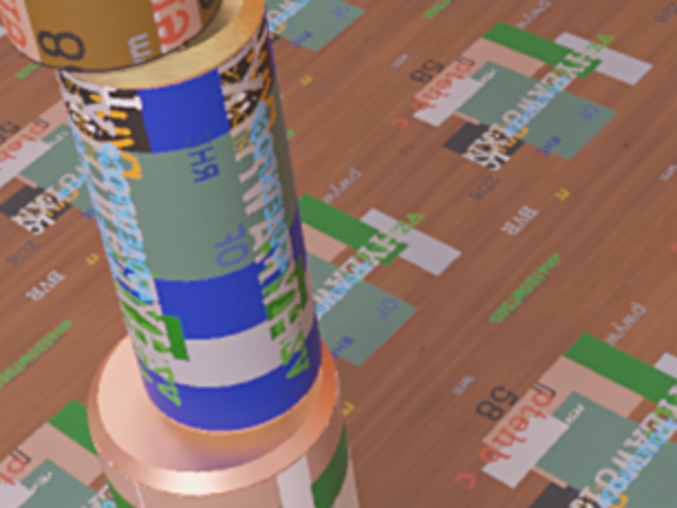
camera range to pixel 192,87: 0.39 m
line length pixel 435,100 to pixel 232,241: 0.44 m
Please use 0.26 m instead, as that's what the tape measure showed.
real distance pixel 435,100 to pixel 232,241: 0.26 m
